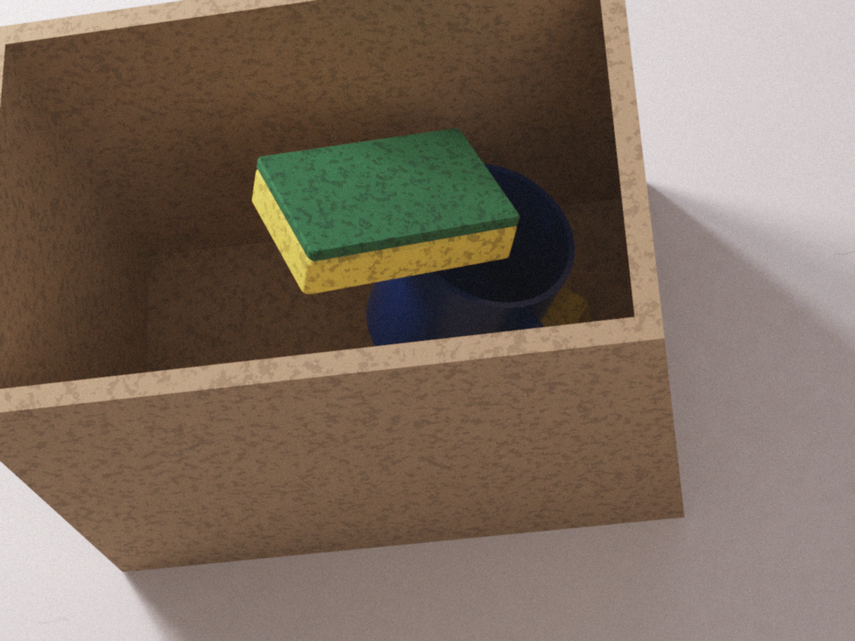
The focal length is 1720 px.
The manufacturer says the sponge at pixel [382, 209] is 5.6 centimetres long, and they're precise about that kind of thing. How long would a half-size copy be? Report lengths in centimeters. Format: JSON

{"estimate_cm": 2.8}

